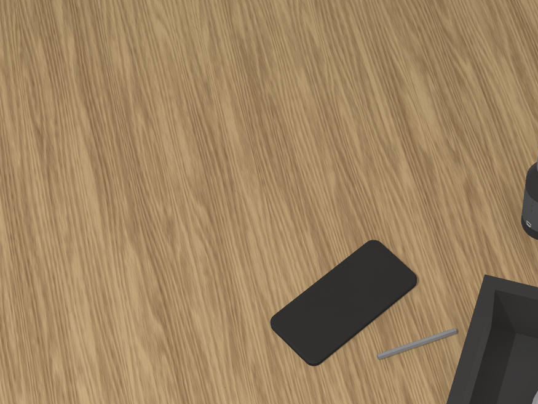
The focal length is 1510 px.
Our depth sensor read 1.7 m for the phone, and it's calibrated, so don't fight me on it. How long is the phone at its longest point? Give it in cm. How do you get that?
Distance from the camera ≈ 170.0 cm, as given
Edges: (289, 346), (396, 258)
Apparent span = √((396 − 289)² + (346 − 258)²) = 139 px
Actual span = distance from the camera × apparent span ÷ focal length = 170.0 × 139 ÷ 1510 = 15.6 cm
